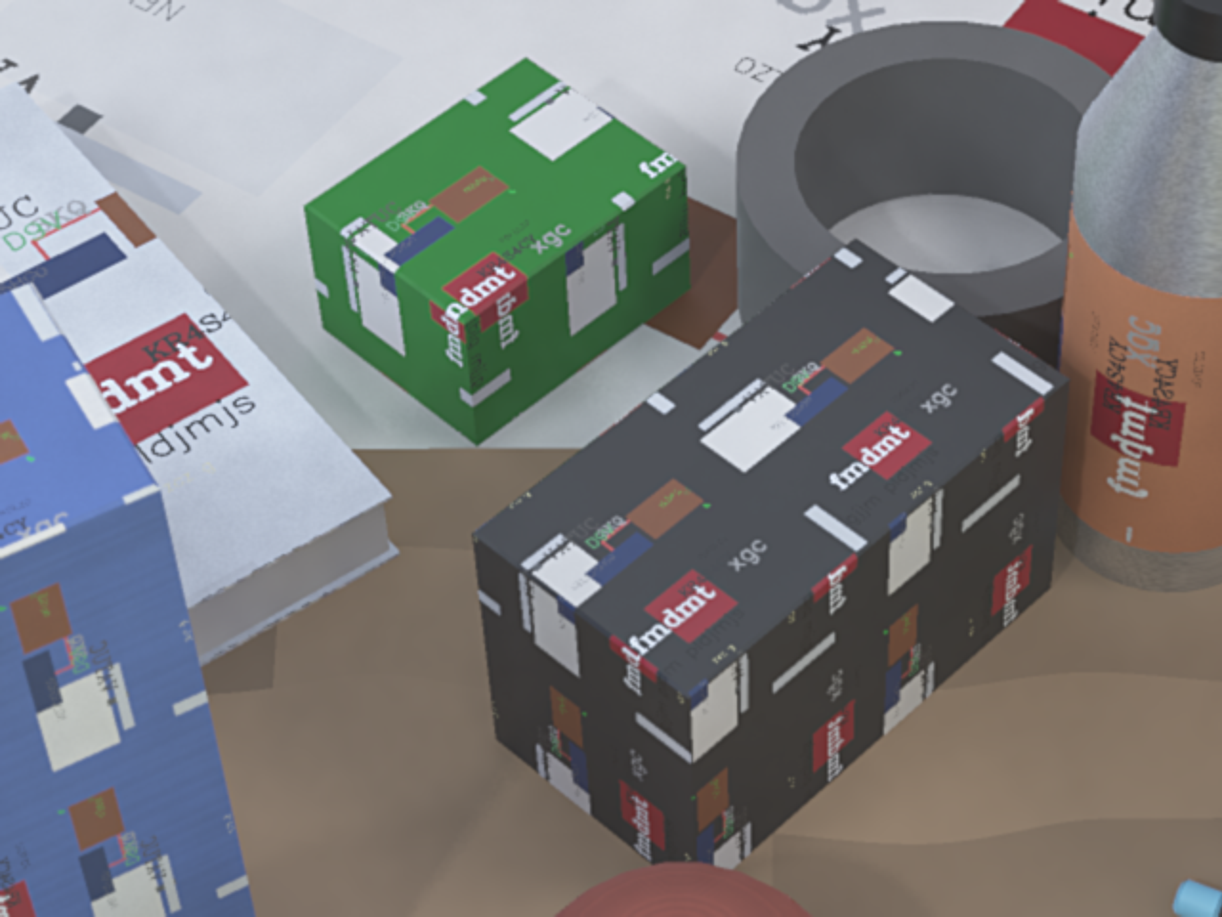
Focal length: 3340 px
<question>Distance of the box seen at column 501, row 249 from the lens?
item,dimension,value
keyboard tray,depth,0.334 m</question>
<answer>approx. 0.806 m</answer>
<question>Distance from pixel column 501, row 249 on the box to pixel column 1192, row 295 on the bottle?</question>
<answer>approx. 0.181 m</answer>
